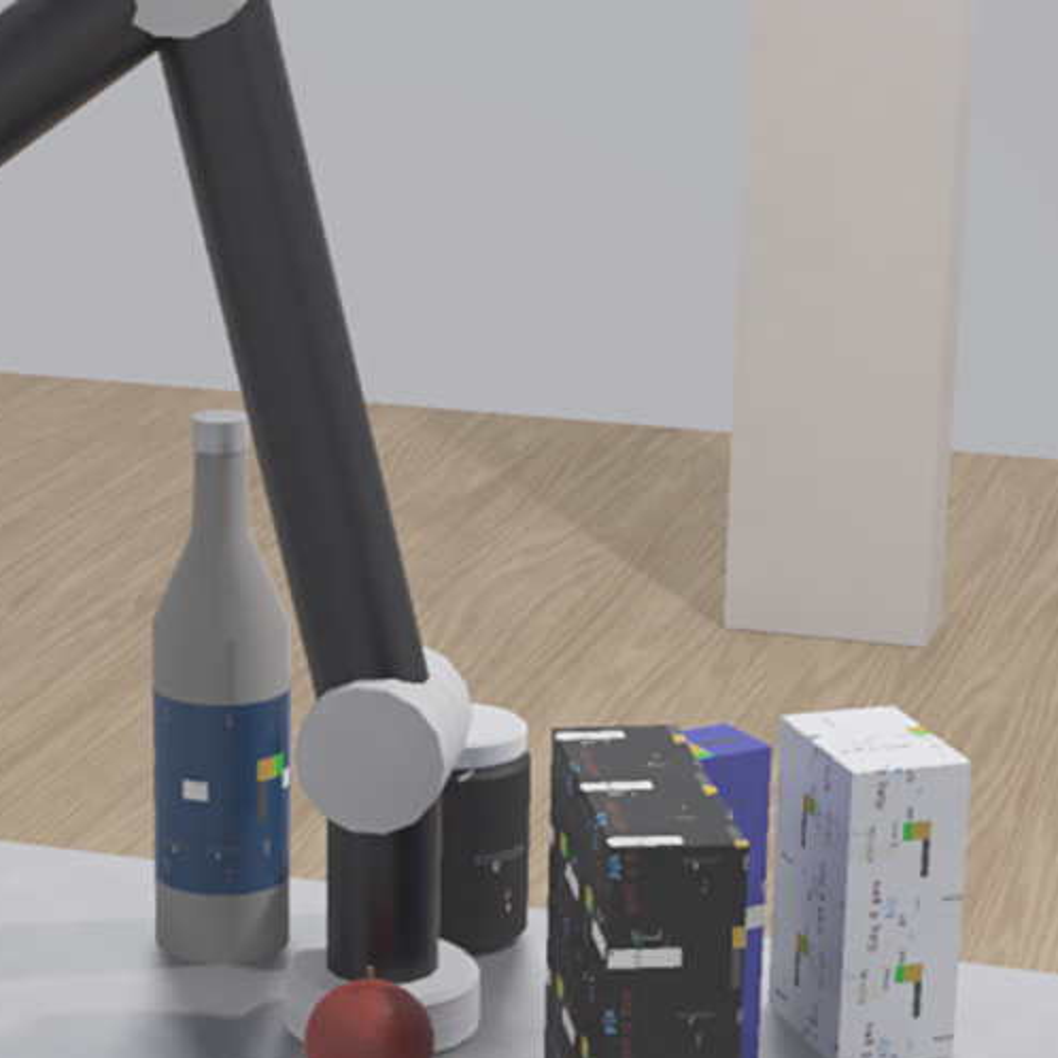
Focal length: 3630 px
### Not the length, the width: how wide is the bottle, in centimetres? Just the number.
7

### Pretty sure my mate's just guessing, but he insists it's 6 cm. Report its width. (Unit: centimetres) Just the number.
7

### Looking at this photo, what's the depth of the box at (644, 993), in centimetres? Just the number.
162

